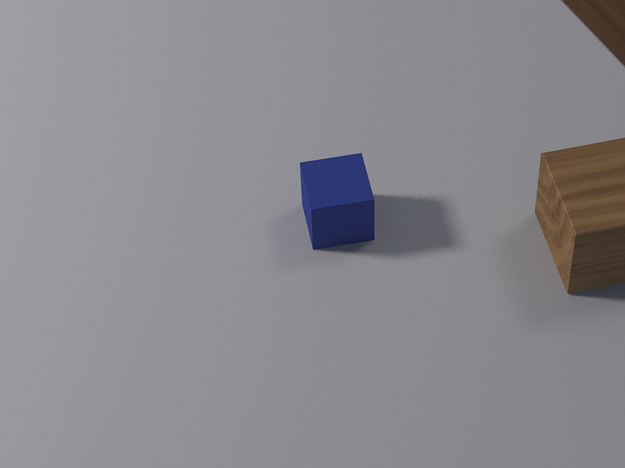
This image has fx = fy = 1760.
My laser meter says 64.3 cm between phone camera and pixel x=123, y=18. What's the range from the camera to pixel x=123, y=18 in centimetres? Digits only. 64.3
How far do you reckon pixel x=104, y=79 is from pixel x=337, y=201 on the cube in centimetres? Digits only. 11.4
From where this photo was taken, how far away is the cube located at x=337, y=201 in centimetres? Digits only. 55.7
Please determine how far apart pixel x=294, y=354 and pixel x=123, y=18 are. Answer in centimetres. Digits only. 16.5
